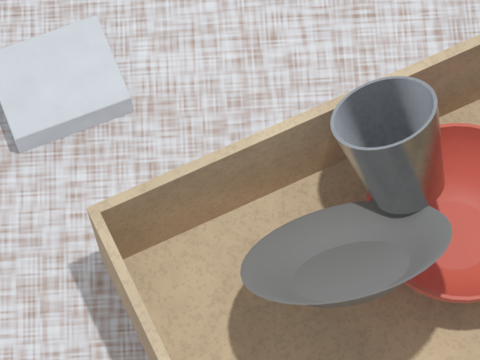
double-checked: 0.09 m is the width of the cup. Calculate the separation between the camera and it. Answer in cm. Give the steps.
Physical size = 9.0 cm (as stated)
Opposite edges: (354, 169), (438, 118)
Size in pixels = √((438 - 354)² + (169 - 118)²) = 98 px
Focal length ≈ 1620 px
Depth = focal length · physical size / size in pixels = 1620 · 9.0 / 98 = 148.8 cm
